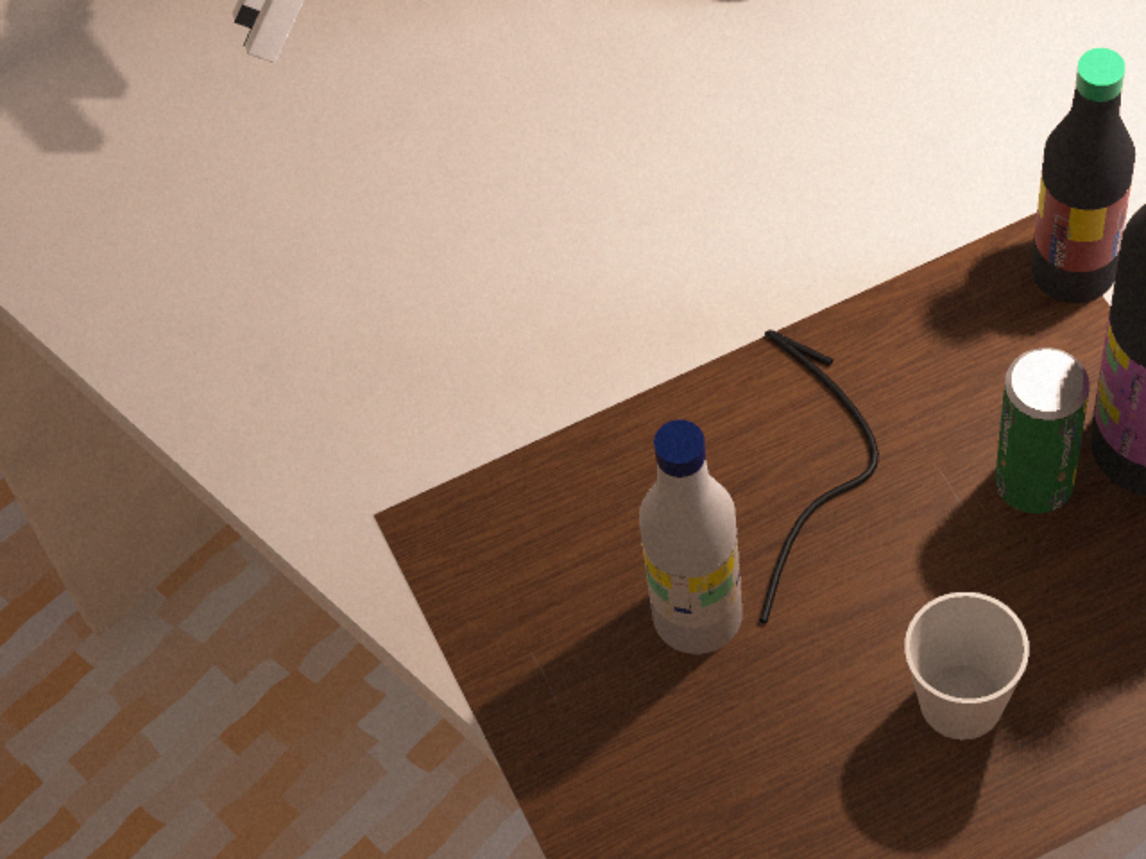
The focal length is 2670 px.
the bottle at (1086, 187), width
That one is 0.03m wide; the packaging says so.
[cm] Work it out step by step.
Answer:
Real size = 3.0 cm (given)
There's nothing to calculate: the width is 3.0 cm.
